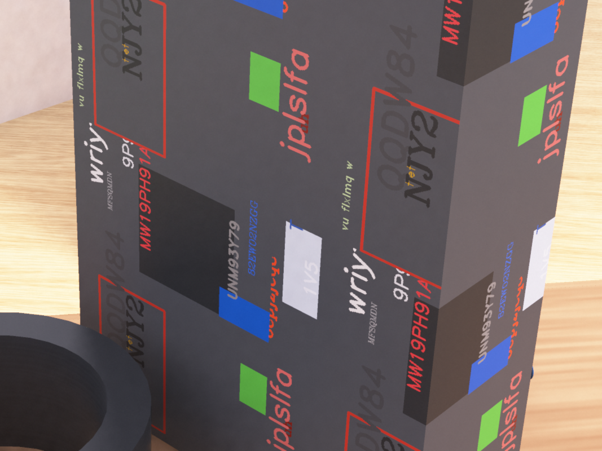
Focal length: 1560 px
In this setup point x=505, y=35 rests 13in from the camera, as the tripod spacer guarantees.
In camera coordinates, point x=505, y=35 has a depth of 13in.
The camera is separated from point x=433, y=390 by 14in.
